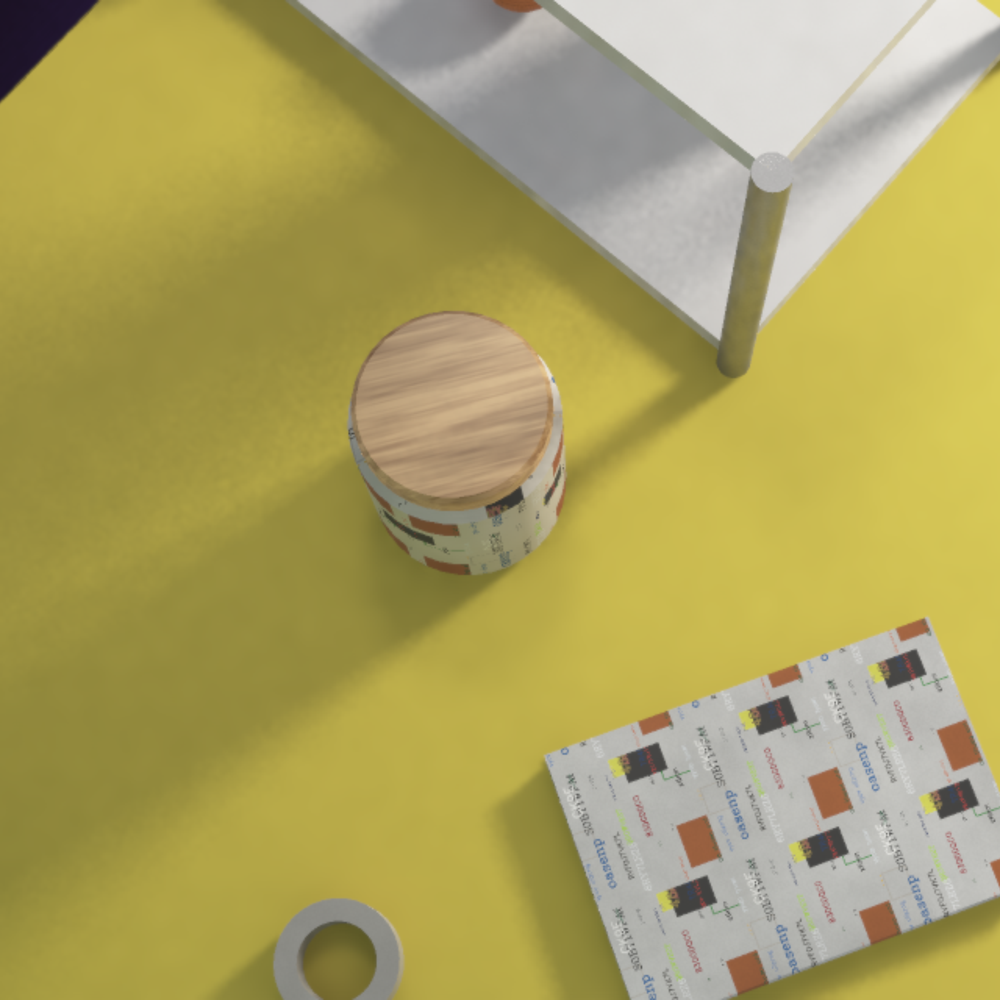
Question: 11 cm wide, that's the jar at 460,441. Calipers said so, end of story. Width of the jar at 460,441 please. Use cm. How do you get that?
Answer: True size = 11.0 cm (your figure)
There's nothing to calculate: the width is 11.0 cm.
